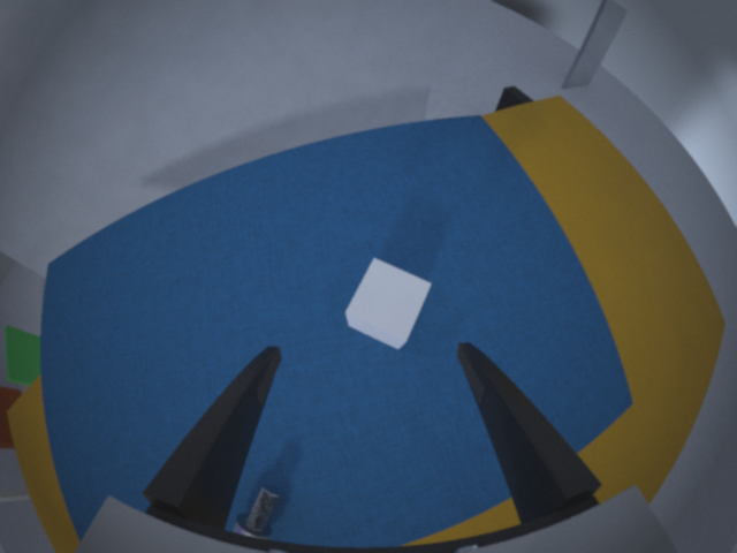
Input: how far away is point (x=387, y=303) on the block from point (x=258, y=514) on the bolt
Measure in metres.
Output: It comes to 0.19 m.
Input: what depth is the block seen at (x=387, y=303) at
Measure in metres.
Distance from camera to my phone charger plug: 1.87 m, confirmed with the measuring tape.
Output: The block seen at (x=387, y=303) sits about 0.19 m away.
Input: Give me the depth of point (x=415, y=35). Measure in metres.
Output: I'd say 0.51 m.
